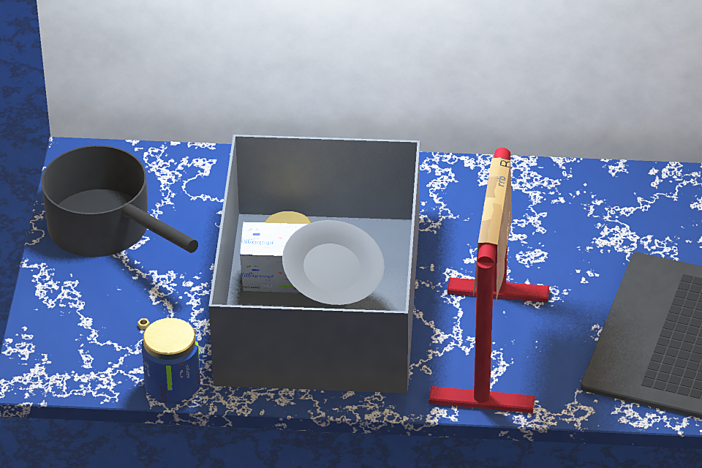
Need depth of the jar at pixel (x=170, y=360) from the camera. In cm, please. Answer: 446 cm
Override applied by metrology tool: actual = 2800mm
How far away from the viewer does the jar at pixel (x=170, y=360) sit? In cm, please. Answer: 280 cm
